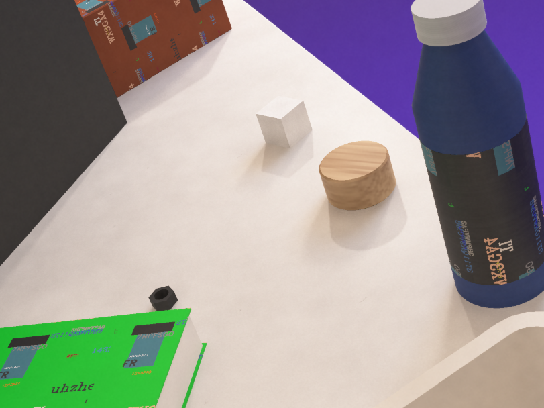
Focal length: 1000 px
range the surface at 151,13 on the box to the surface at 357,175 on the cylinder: 29.8 centimetres
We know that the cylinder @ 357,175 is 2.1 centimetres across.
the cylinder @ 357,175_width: 2.1 centimetres
